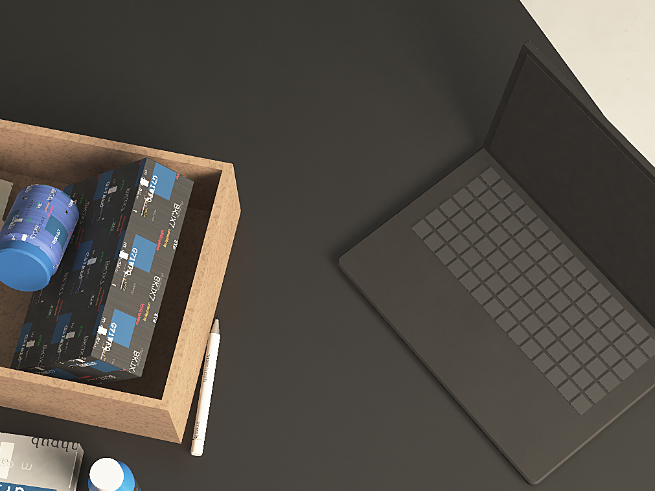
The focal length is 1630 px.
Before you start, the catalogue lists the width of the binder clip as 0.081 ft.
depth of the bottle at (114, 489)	5 ft
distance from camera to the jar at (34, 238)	5.1 ft
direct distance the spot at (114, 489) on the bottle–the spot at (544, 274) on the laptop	1.6 ft
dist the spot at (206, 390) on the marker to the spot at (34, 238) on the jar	0.8 ft
